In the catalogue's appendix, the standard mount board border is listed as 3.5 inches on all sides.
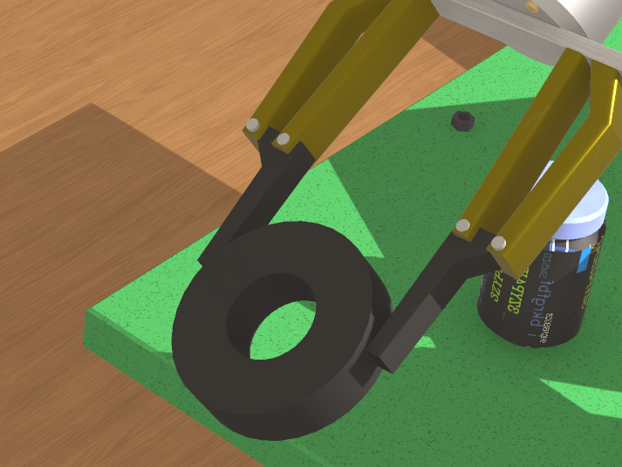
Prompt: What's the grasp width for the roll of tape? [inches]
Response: 2.8 inches

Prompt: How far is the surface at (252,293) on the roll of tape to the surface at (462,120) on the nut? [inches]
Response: 29.3 inches

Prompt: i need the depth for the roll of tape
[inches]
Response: 31.8 inches

